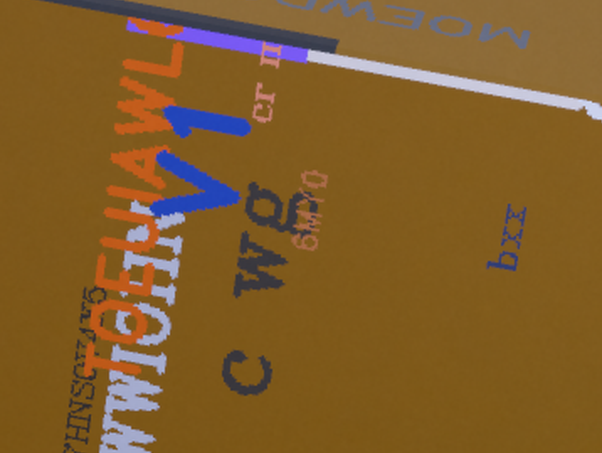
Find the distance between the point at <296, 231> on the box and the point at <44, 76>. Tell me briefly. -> Estimated: 40 mm.
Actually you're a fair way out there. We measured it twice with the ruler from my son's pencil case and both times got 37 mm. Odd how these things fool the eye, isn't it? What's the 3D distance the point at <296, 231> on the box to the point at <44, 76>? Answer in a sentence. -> It comes to 37 mm.
